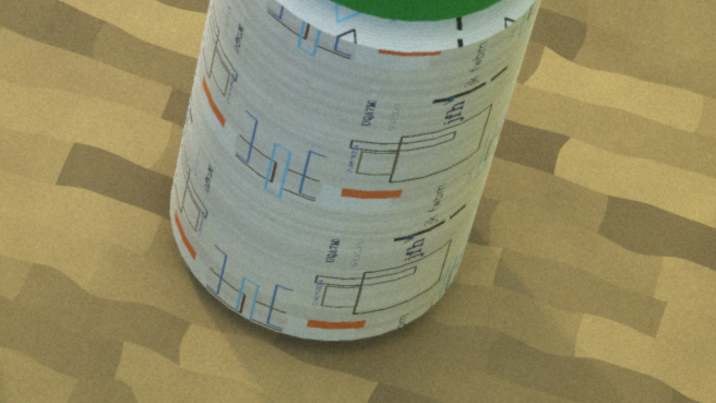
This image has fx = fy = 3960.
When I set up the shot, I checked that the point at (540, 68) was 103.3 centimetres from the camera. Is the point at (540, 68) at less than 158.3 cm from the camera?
Yep.

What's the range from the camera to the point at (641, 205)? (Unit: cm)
~101 cm.

